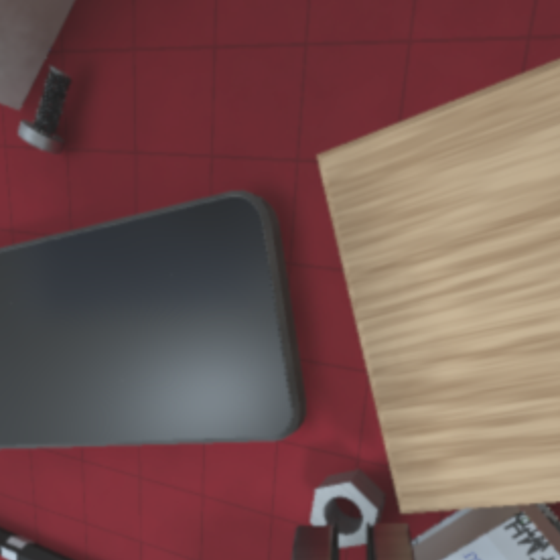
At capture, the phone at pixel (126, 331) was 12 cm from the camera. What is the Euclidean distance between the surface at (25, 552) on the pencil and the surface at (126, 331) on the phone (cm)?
9.3 cm
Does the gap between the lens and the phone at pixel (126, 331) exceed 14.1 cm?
no
